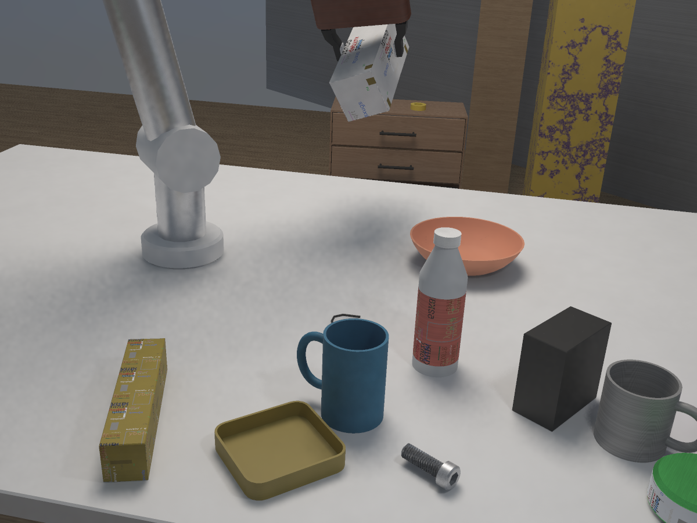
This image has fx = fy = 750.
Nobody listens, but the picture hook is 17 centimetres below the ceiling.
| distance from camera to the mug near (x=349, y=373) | 75.1 centimetres. |
